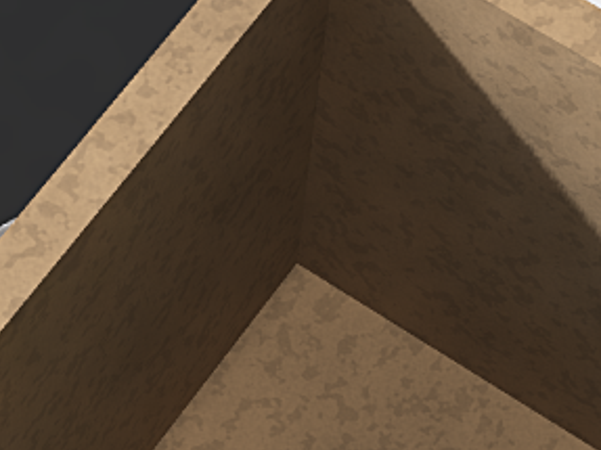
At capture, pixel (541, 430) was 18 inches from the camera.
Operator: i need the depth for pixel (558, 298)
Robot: 17 inches
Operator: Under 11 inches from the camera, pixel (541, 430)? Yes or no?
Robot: No
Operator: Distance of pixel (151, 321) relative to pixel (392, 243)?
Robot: 2 inches
